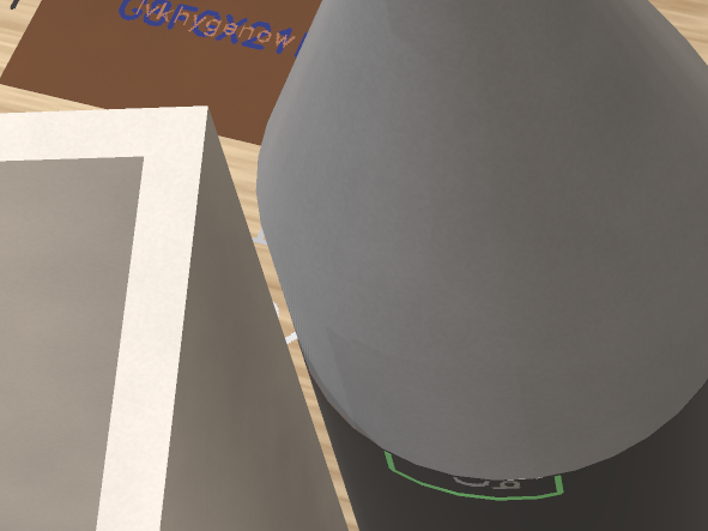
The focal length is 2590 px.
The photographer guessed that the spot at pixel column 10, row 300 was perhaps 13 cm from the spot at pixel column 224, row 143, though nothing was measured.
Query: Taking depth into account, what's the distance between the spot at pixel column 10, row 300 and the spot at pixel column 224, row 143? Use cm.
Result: Straight line: 17.5 cm.
